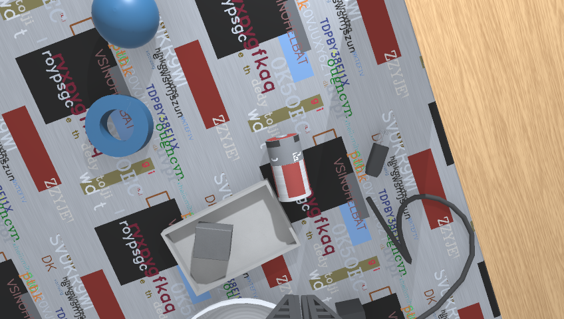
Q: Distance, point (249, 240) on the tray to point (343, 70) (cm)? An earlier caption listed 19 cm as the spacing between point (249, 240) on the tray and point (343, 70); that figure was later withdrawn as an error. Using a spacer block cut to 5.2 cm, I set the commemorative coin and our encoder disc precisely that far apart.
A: 19.7 centimetres
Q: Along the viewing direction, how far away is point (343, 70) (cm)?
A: 41.7 centimetres
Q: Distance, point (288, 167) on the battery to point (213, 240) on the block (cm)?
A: 10.6 centimetres
